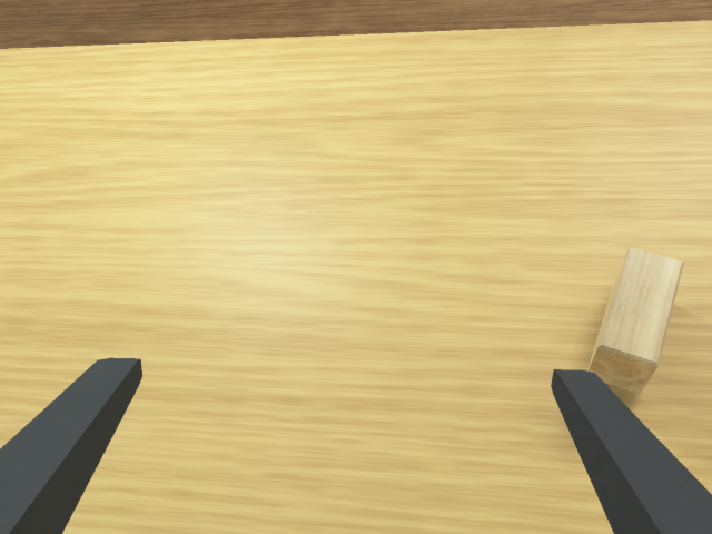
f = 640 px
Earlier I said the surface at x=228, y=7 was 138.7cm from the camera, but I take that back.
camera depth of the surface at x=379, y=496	37.9cm
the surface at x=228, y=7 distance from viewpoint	176.1cm
